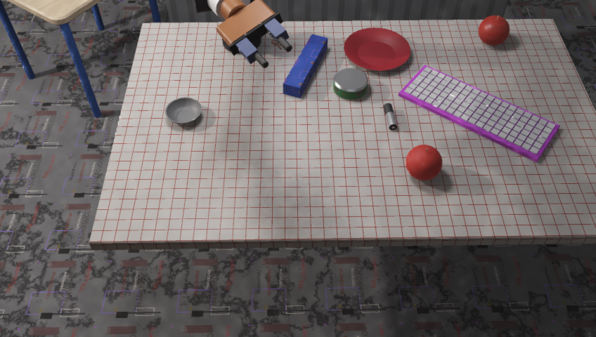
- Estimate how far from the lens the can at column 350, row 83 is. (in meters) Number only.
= 1.45
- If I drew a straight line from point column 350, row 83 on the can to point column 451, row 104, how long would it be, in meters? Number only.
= 0.25
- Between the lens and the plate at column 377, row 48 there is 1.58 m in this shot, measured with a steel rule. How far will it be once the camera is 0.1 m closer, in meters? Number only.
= 1.48
